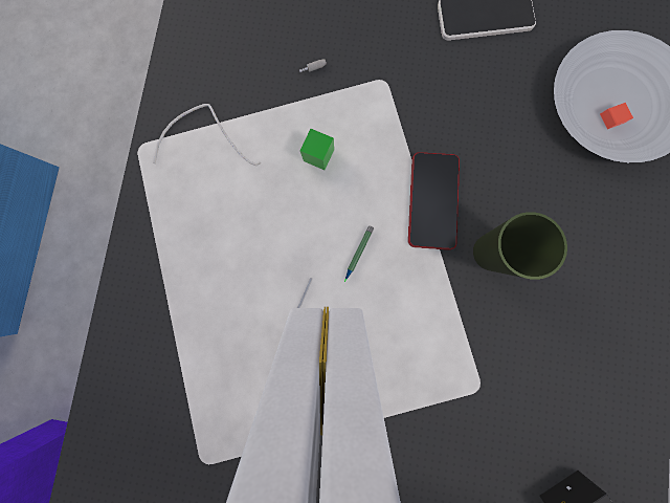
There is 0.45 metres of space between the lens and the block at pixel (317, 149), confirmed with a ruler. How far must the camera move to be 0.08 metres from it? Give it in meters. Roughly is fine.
0.37 metres

